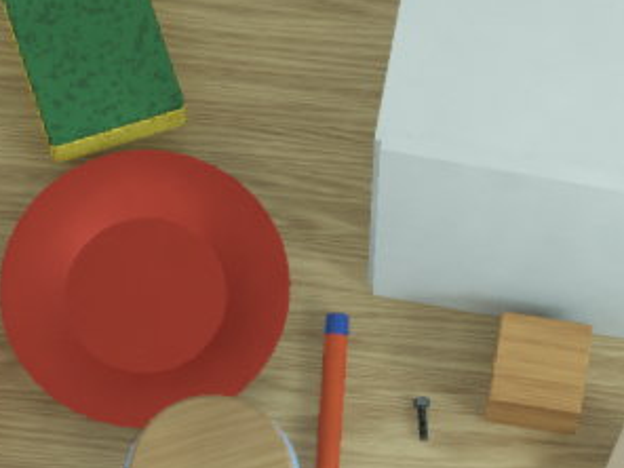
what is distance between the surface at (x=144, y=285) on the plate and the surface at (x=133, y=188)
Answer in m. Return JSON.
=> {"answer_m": 0.05}
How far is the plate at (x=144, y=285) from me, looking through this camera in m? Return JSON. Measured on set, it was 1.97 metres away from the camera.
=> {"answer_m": 1.97}
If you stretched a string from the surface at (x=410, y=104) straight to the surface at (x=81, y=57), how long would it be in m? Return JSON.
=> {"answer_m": 0.27}
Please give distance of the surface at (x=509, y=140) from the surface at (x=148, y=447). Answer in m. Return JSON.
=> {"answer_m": 0.23}
